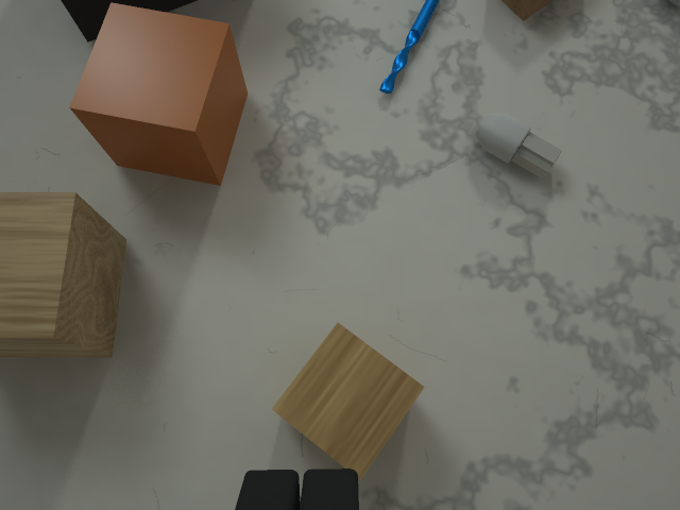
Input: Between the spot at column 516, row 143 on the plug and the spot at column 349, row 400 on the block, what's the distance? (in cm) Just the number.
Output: 12.2
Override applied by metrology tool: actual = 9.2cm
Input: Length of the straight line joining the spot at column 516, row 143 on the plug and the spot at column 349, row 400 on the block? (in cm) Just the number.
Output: 9.2
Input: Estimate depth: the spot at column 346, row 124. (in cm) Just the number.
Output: 18.5
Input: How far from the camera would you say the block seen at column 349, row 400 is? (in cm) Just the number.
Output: 13.5
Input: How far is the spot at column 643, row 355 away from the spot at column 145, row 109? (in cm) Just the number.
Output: 15.2
